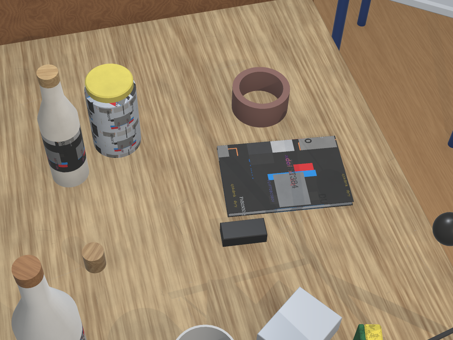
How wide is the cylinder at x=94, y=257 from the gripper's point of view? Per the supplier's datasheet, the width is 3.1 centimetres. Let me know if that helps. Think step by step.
Actual span ≈ 3.1 cm (your figure)
There's nothing to calculate: the width is 3.1 cm.
